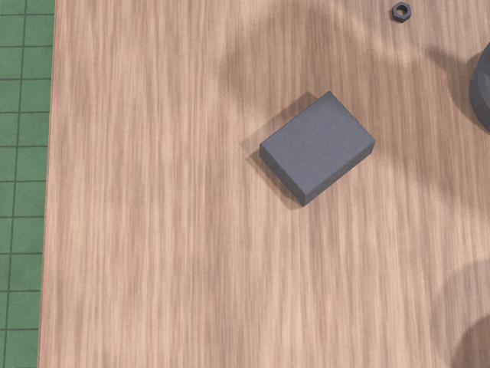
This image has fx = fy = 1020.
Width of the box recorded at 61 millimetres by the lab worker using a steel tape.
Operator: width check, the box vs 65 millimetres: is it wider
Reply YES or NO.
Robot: NO
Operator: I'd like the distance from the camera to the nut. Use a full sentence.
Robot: The depth of the nut is 685 millimetres.
